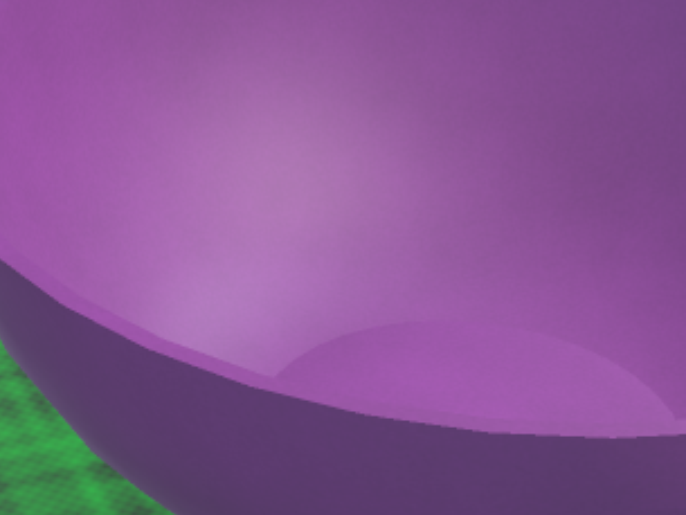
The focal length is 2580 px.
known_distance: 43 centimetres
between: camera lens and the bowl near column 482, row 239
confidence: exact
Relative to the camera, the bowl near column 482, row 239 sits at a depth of 43 centimetres.
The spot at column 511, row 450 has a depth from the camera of 29 centimetres.
